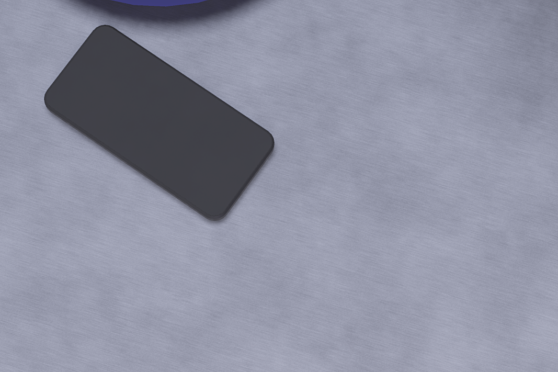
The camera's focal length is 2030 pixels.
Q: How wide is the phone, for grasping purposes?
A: 7 centimeters
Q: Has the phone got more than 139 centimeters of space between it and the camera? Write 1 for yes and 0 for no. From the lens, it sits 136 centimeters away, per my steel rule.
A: 0
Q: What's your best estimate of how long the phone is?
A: 15 centimeters
